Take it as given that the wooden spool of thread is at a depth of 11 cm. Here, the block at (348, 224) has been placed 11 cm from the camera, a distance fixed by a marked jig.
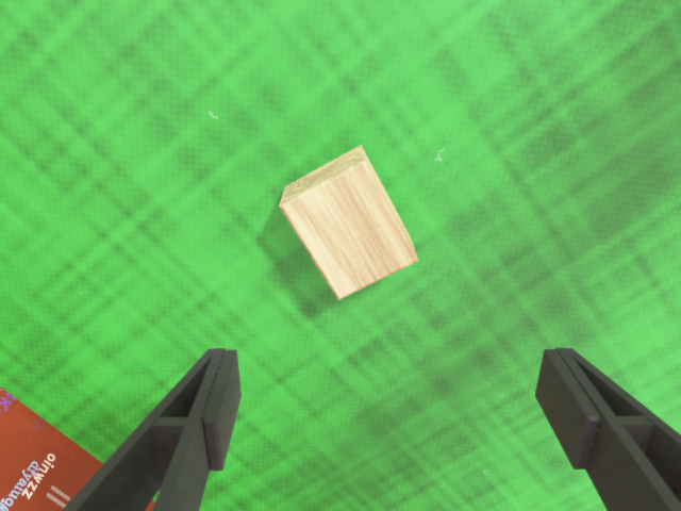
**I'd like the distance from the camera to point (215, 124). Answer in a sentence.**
Measured from the camera, point (215, 124) is 11.7 cm away.

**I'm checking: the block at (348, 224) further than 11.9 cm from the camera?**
No

